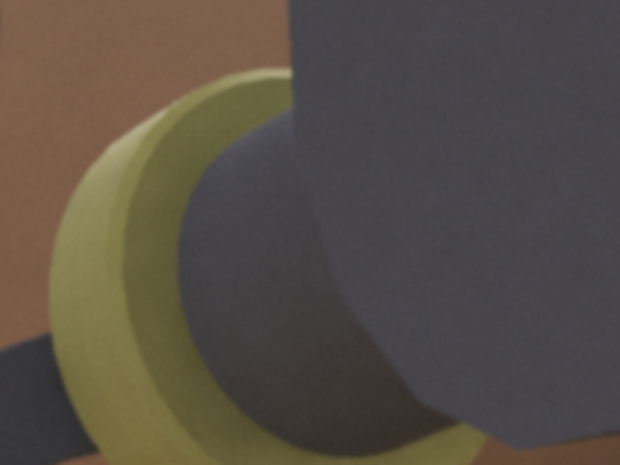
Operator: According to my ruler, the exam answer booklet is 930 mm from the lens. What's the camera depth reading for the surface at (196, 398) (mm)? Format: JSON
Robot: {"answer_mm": 588}
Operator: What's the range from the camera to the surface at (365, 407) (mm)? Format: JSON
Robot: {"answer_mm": 570}
